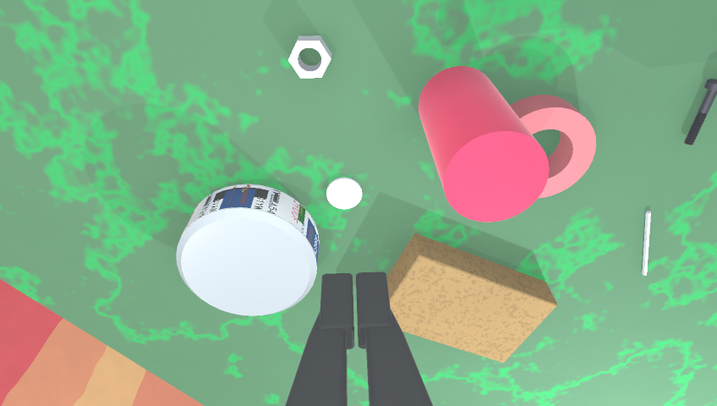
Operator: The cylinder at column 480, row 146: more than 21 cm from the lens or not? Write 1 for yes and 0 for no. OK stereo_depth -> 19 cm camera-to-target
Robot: 0
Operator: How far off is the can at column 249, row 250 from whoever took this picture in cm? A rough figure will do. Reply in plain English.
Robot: 28 cm from the camera.
